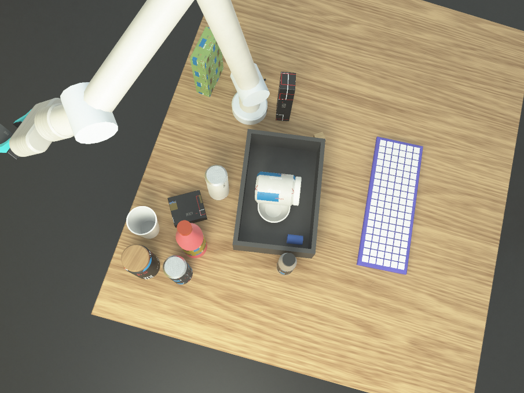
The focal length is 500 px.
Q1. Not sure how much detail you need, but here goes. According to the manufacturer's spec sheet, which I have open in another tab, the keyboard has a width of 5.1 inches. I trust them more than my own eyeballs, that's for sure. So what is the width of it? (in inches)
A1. 5.1 inches

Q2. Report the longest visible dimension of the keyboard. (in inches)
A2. About 13.9 inches

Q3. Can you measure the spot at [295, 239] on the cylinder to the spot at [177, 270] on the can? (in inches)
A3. About 12.1 inches

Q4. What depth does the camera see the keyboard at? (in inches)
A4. About 52.3 inches

